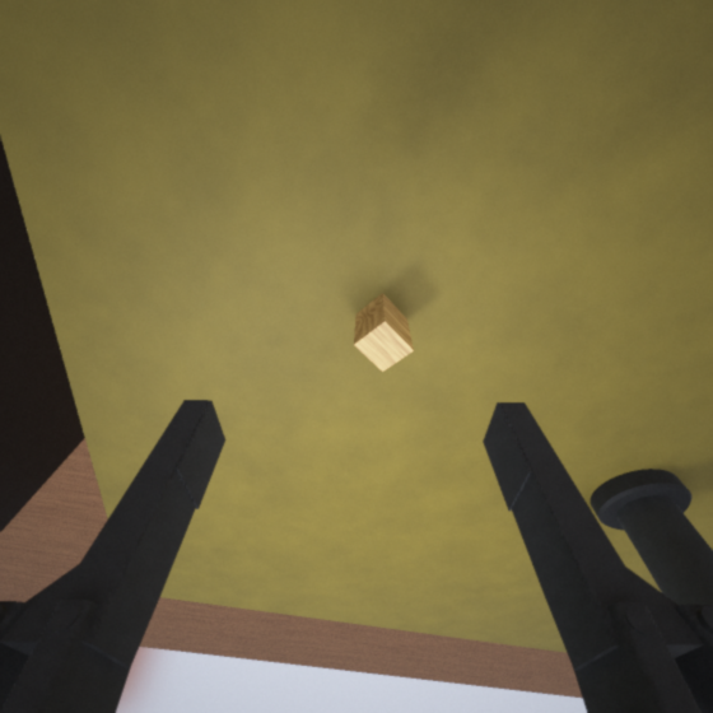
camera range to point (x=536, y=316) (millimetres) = 253
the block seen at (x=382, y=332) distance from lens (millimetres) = 215
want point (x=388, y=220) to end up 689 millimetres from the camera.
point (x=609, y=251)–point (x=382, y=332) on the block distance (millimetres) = 162
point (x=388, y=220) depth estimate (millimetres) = 216
